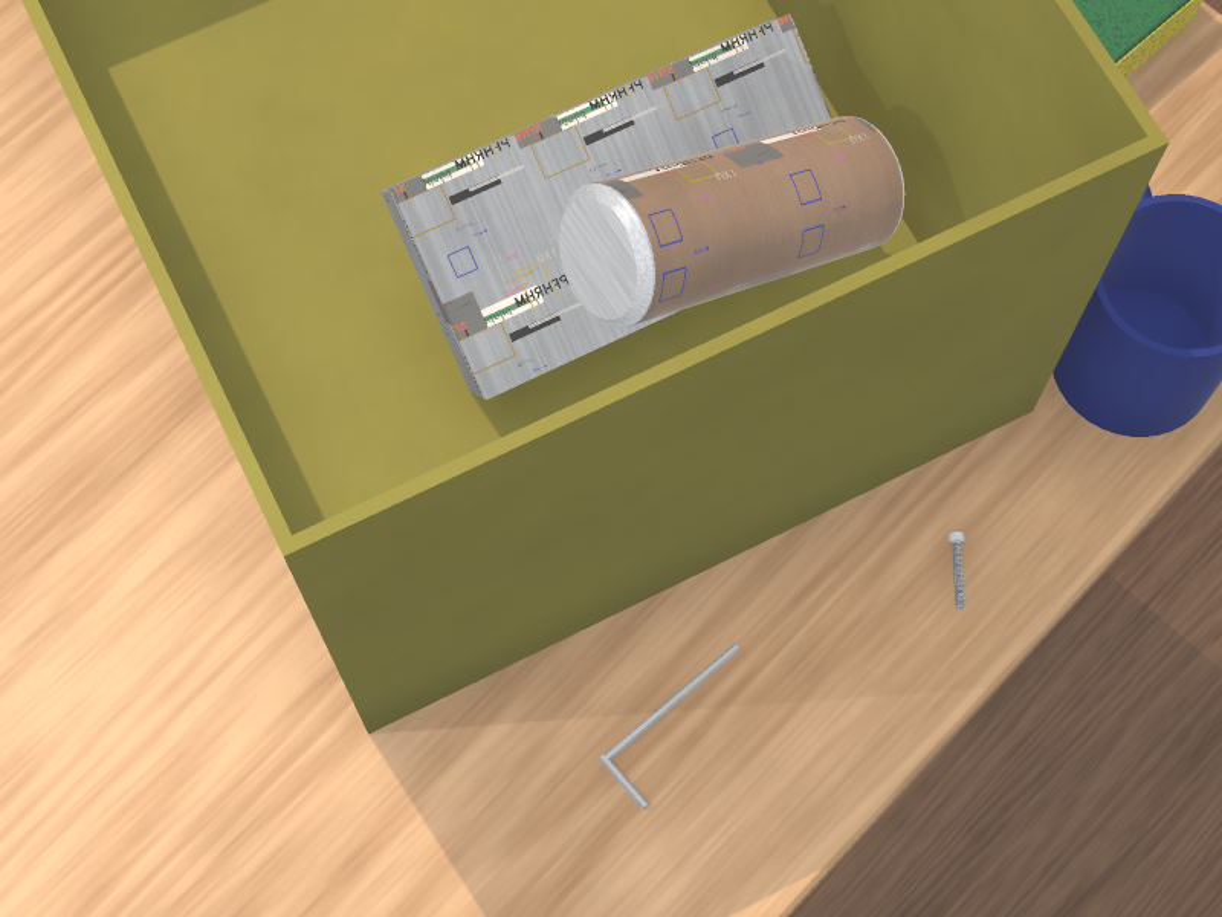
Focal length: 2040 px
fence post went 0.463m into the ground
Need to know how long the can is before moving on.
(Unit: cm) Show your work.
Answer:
Distance from the camera ≈ 76.2 cm
Opposite edges: (563, 269), (898, 162)
Size in pixels = √((898 - 563)² + (269 - 162)²) = 352 px
Physical size = distance from the camera × size in pixels / focal length = 76.2 × 352 / 2040 = 13.1 cm
